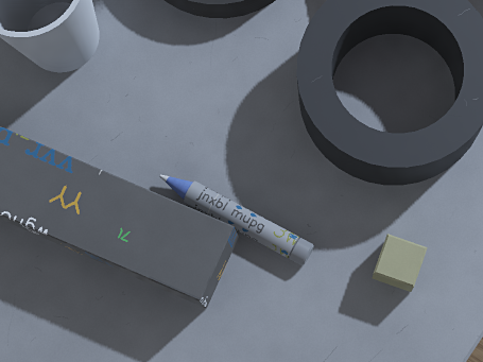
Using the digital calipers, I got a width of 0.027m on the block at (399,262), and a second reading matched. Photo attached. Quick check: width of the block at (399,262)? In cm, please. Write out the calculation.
Physical span: about 2.7 cm (your figure)
So the width is 2.7 cm.
